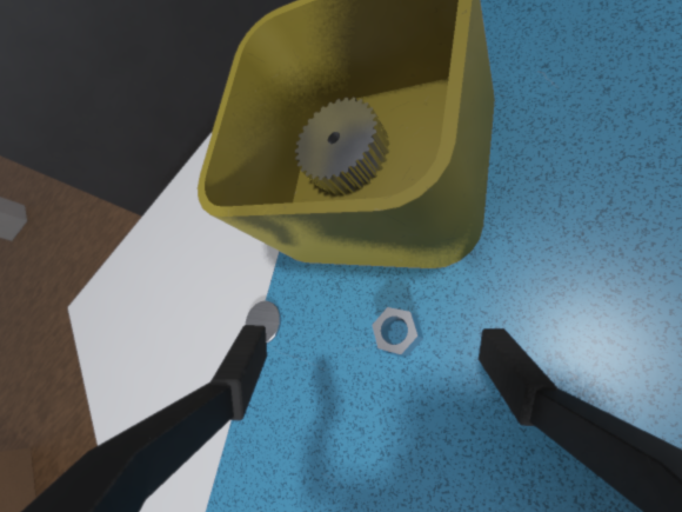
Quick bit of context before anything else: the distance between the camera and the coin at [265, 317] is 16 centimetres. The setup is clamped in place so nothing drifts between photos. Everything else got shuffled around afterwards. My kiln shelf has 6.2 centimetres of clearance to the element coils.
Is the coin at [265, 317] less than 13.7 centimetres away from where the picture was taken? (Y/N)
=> N.
